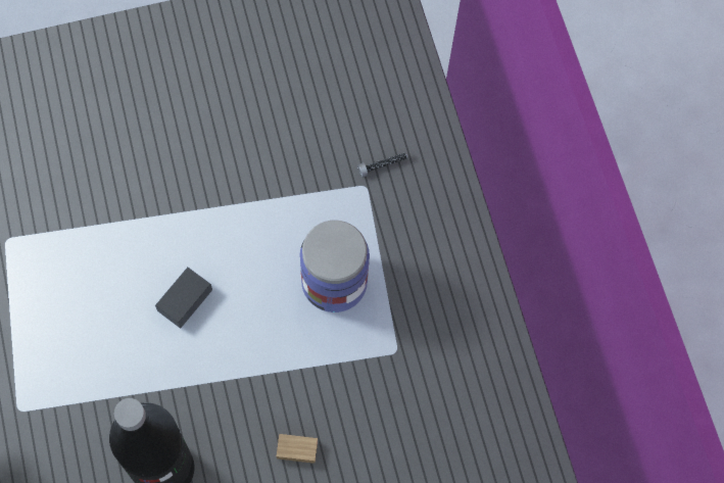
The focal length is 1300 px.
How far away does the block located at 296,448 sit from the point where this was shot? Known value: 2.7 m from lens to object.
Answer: 2.7 m
